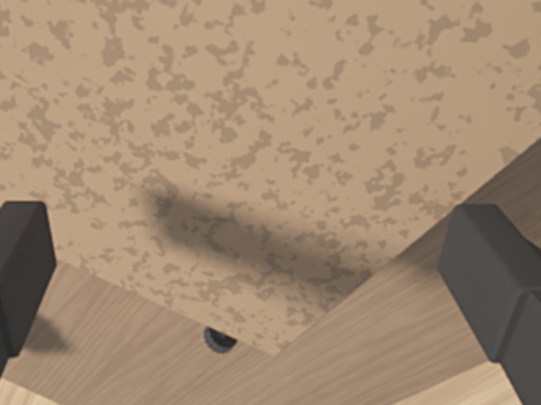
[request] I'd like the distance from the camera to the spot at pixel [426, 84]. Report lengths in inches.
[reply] Estimated at 3.3 in.
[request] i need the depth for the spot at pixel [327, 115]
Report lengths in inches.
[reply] Roughly 3.5 in.
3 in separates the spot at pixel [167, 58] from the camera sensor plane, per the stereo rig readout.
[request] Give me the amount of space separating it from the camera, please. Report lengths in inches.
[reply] The stated value is 3 in.
